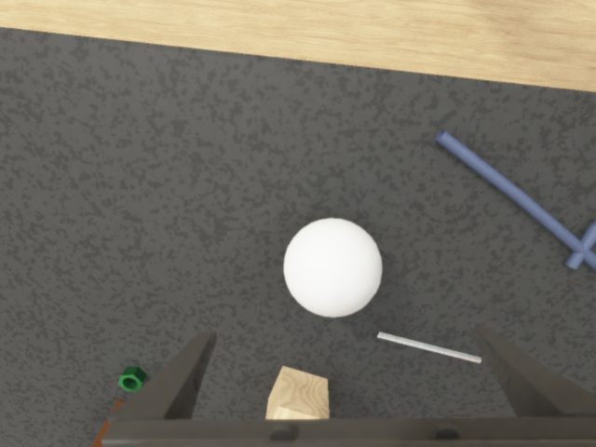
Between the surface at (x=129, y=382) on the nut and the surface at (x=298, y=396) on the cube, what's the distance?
10.3 centimetres

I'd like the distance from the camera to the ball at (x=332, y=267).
13.8 centimetres

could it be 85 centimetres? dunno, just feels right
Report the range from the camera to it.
13.8 centimetres

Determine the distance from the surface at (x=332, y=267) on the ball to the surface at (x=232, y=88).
8.6 centimetres

